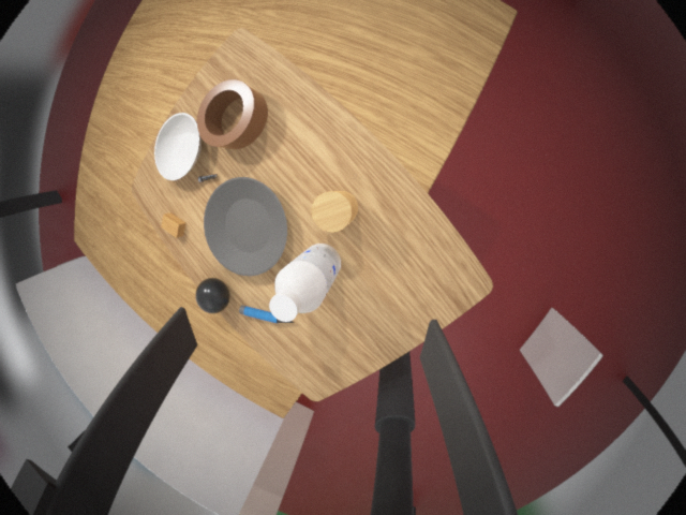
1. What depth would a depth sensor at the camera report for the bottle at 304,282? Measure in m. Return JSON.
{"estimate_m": 0.269}
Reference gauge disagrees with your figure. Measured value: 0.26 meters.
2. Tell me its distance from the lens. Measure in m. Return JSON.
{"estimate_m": 0.26}
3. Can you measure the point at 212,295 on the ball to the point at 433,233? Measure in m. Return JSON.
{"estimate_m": 0.359}
